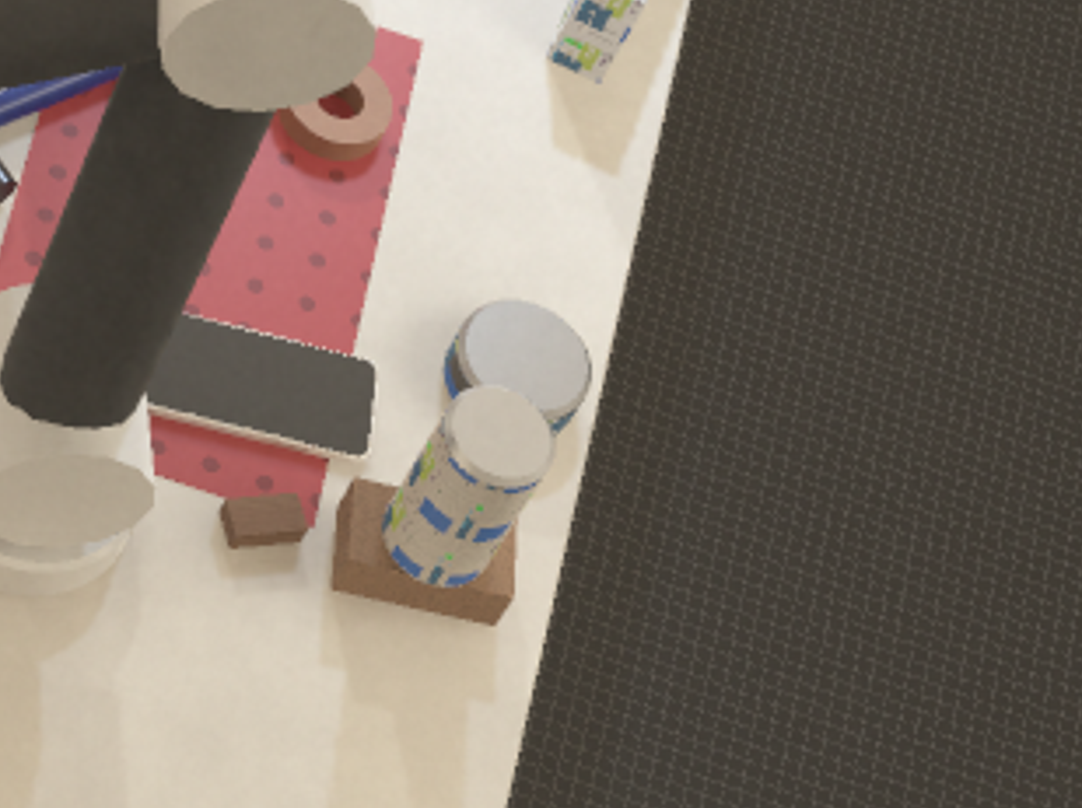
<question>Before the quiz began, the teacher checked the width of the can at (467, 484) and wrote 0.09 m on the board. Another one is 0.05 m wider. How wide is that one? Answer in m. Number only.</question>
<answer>0.14</answer>
